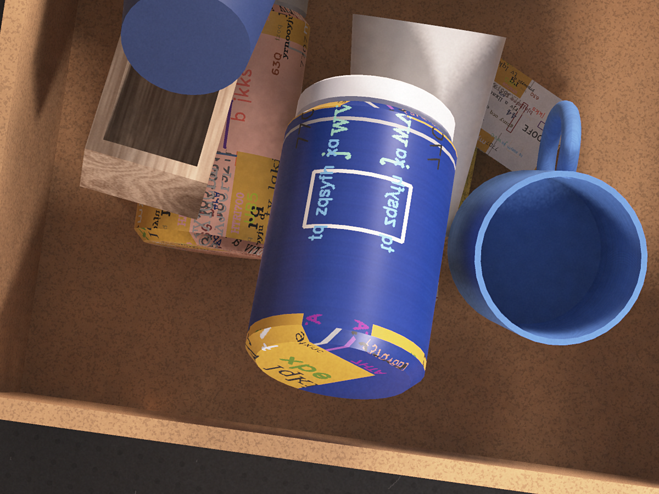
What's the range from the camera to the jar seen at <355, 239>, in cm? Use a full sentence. Along the camera's viewing axis, the jar seen at <355, 239> is 93.1 centimeters out.
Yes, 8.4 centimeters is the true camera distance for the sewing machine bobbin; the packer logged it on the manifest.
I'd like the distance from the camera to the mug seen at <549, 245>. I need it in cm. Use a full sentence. The mug seen at <549, 245> sits 106.8 centimeters from the camera.
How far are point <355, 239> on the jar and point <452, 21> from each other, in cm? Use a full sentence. From point <355, 239> on the jar to point <452, 21> it is 26.4 centimeters.
